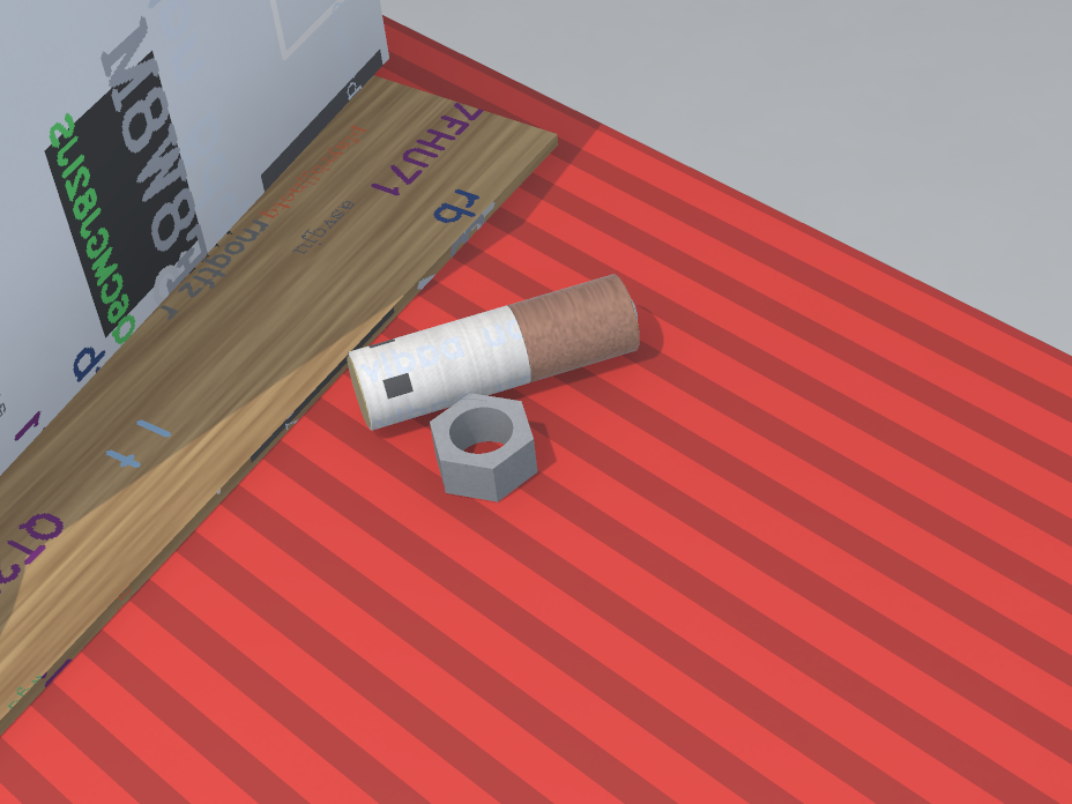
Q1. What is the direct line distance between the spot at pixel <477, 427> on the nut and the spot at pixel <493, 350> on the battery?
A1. 1.4cm

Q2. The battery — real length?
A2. 5.1cm

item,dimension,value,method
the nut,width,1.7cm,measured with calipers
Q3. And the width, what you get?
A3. 1.7cm

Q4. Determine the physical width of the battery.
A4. 1.4cm

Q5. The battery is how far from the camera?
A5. 34.8cm

